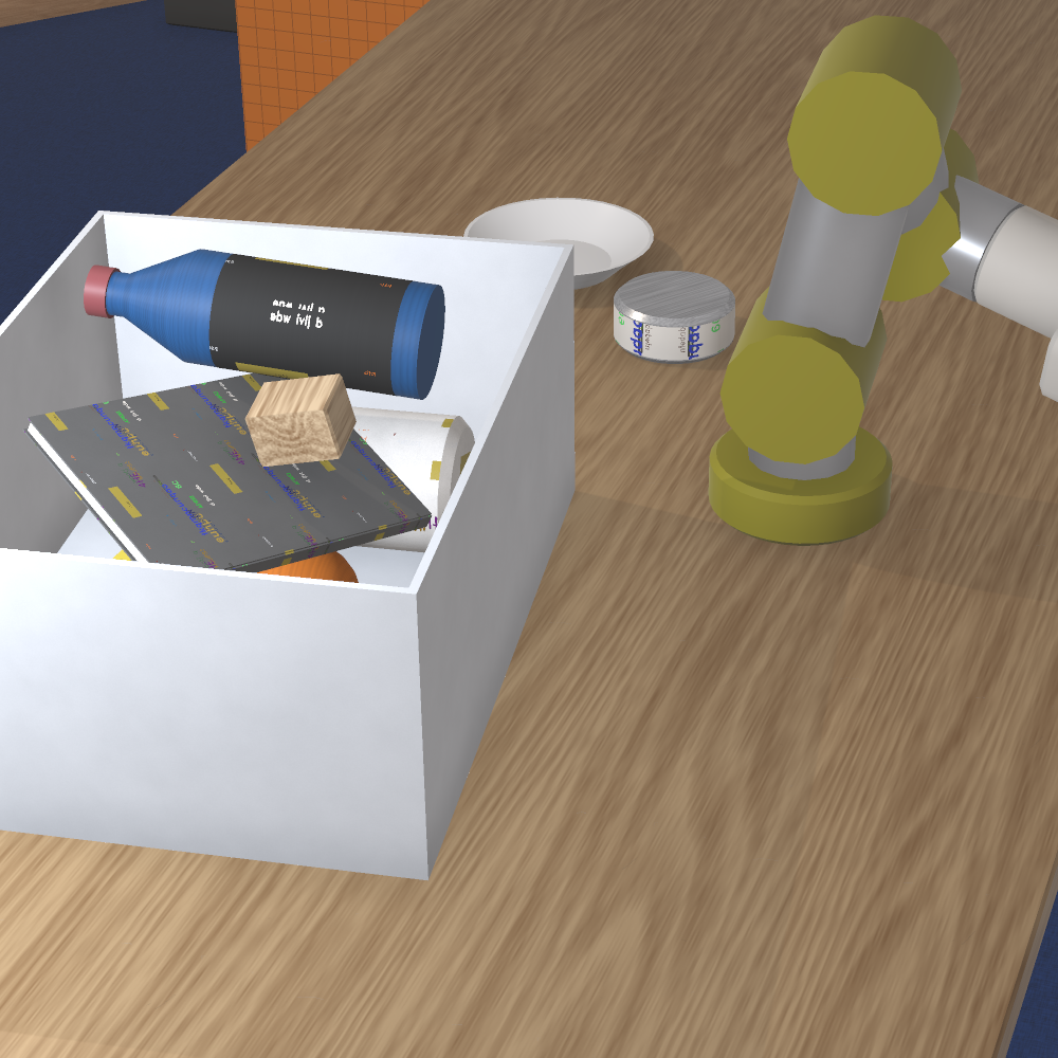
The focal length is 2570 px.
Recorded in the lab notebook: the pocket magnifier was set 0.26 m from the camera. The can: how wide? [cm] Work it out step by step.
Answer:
Distance from the camera ≈ 177.7 cm
Opposite edges: (614, 317), (734, 317)
Apparent size = 734 - 614 = 120 px
Real size = distance from the camera · apparent size / focal length = 177.7 · 120 / 2570 = 8.3 cm
